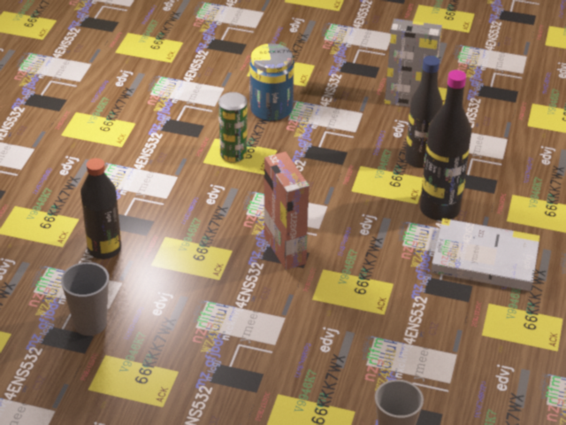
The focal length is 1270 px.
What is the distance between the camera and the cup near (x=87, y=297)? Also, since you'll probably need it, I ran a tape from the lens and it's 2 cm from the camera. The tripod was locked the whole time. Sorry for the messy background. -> I think there's been a mix-up: it looks like 2.03m, not 2 cm.
